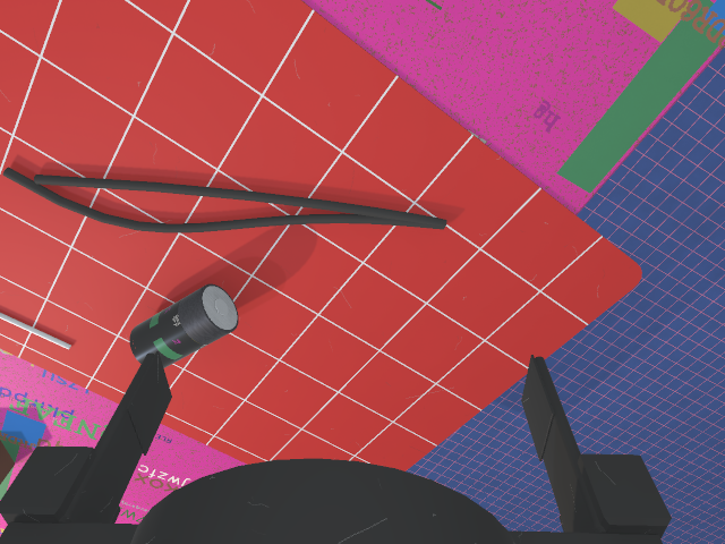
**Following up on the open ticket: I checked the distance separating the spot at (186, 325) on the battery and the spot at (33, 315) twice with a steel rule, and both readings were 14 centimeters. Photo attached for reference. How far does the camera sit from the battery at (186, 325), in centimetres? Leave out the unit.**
35

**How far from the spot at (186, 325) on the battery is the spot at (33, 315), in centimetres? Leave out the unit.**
14

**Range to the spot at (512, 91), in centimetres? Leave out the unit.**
29.5

